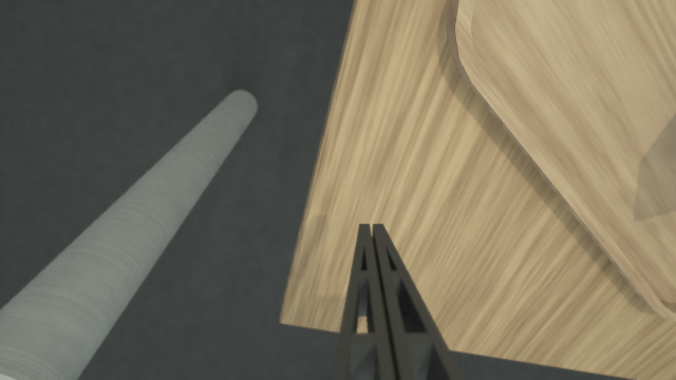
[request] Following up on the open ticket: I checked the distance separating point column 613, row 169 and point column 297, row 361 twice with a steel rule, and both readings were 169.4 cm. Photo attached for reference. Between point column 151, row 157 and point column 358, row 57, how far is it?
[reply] 111 cm
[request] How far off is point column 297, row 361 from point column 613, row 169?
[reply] 169.4 cm
